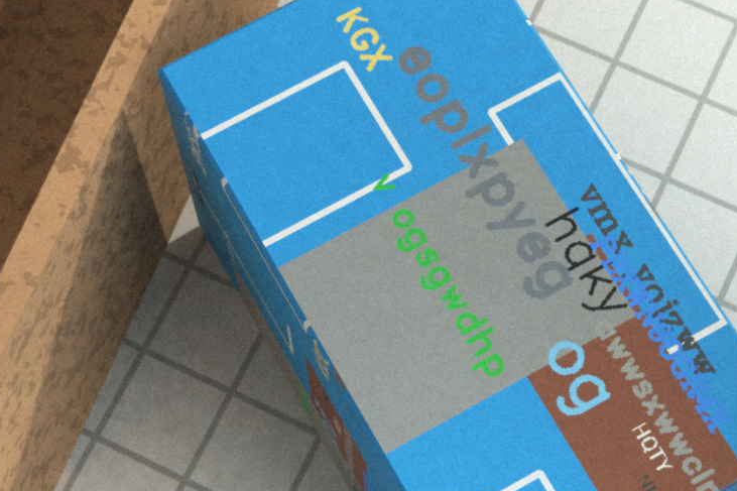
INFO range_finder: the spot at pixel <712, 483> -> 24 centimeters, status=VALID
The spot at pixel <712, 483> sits 24 centimeters from the camera.
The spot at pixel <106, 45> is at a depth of 33.4 centimeters.
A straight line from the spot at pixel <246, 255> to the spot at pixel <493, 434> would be 5.4 centimeters long.
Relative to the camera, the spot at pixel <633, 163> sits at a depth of 32.8 centimeters.
